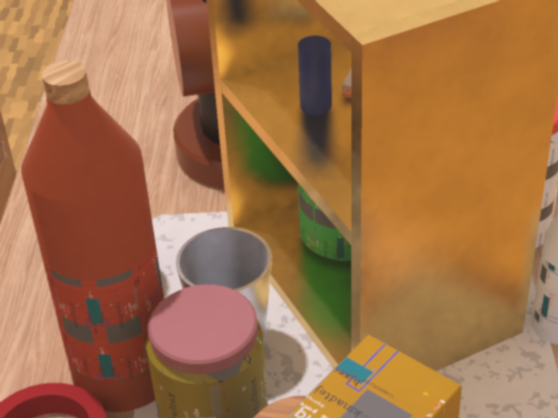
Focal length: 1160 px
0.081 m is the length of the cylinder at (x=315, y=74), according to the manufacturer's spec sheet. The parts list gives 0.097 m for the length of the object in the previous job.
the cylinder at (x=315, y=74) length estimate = 0.081 m.
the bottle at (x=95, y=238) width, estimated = 0.107 m.
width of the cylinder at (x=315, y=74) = 0.033 m.
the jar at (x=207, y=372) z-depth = 1.057 m.
